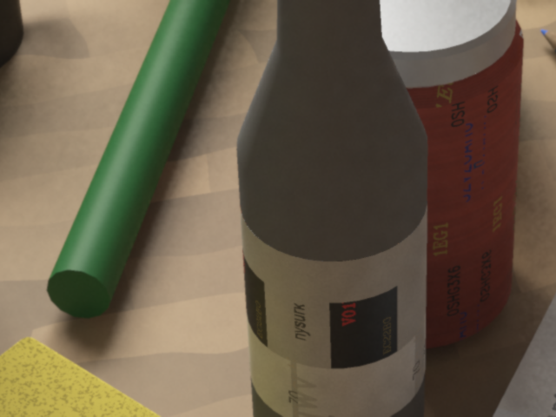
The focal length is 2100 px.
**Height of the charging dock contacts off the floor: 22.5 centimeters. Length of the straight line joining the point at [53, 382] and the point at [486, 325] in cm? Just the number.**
16.7

